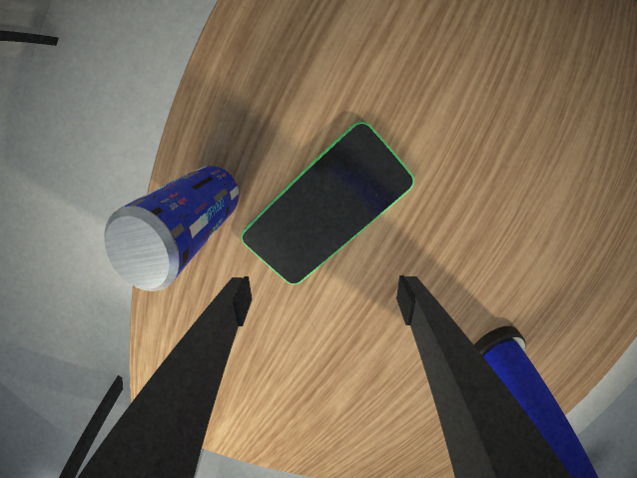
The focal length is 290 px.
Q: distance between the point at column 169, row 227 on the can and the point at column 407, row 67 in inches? 8.8 in
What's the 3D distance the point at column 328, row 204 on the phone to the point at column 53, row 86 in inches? 60.1 in
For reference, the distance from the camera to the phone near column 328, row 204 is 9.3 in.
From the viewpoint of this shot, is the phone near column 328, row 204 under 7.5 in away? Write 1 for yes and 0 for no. 0
